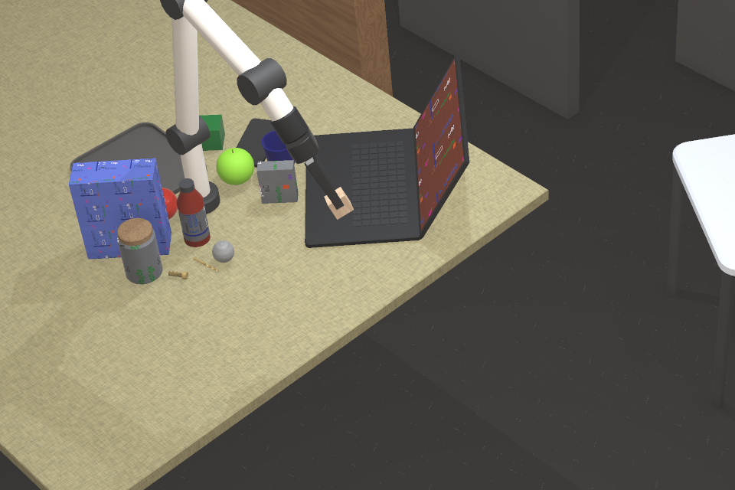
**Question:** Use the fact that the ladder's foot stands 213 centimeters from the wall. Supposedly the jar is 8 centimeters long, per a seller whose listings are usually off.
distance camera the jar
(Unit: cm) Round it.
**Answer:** 335 centimeters

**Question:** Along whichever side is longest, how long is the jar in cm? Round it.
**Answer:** 13 centimeters

